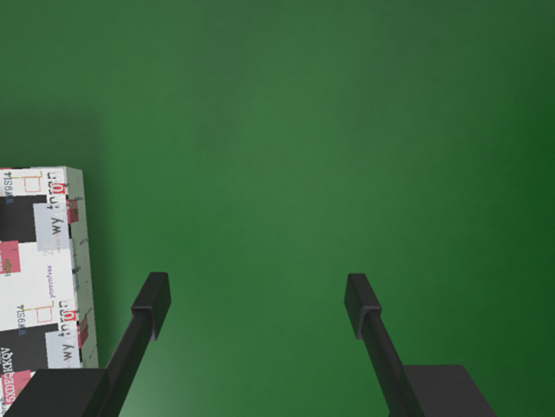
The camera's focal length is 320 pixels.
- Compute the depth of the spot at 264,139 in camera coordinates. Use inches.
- ~7.2 in
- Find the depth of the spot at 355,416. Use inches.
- ~8.2 in
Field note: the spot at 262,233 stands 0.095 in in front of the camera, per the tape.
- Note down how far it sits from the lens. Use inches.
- That 0.095 in doesn't fit this picture. I'd estimate 7.3 in.
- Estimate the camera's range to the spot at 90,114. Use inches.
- ~6.2 in
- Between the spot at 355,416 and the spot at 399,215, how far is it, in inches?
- ~5.2 in
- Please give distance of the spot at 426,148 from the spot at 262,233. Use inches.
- ~4.9 in
